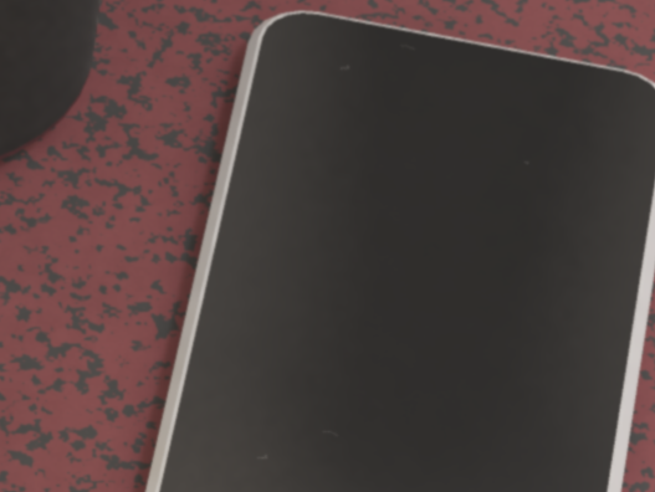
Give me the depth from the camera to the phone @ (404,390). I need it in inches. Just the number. 36.5
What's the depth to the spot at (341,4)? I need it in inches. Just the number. 39.3
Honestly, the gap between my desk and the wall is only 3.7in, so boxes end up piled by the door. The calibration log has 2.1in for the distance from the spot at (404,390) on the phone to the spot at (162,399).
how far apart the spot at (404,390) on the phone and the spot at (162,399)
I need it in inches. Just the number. 2.1
